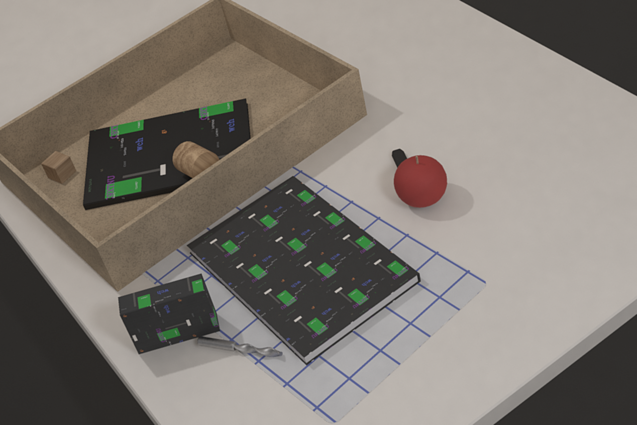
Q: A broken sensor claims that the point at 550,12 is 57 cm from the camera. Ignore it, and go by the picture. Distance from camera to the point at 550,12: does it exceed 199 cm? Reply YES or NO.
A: YES.
